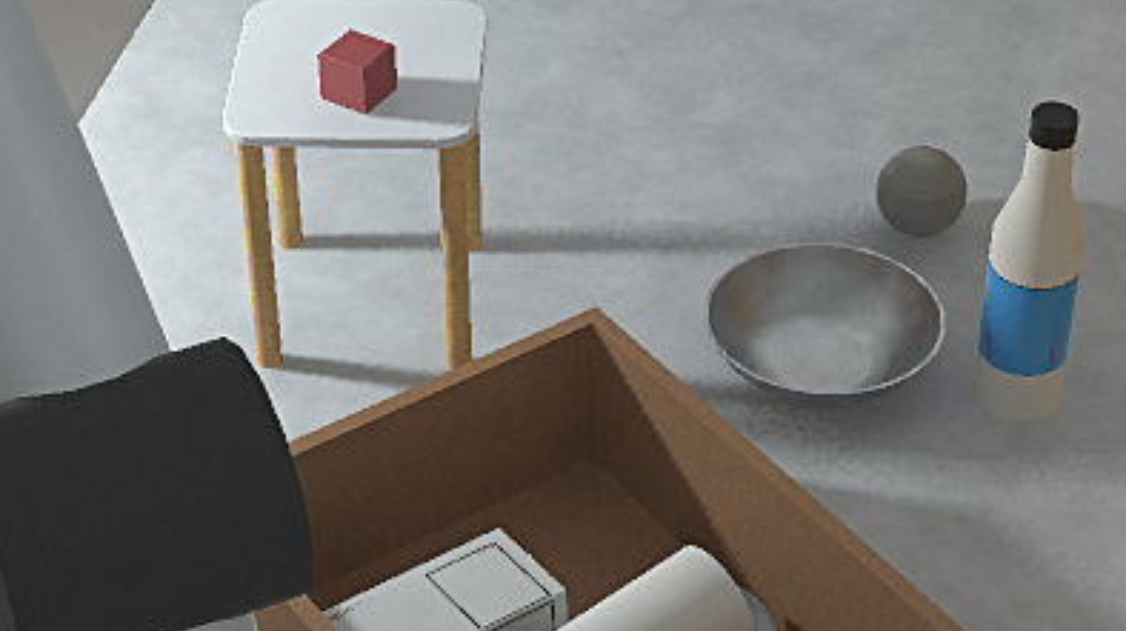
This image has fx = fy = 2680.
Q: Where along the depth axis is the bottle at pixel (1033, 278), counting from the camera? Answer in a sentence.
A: The depth is 6 feet.
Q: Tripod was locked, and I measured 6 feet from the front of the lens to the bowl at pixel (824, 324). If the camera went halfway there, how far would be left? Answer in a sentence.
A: It works out to 3 feet.
